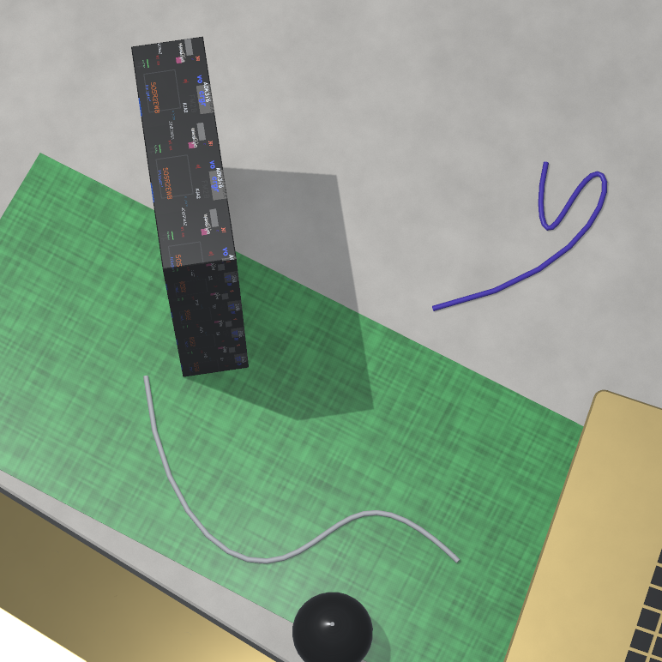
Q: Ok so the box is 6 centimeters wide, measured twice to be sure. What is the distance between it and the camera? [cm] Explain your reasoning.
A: Actual size = 6.0 cm, as given
Endpoints: (154, 212), (227, 201)
Size in pixels = √((227 - 154)² + (212 - 201)²) = 74 px
Focal length ≈ 2930 px
Distance from the camera = focal length · actual size / size in pixels = 2930 · 6.0 / 74 = 237.6 cm
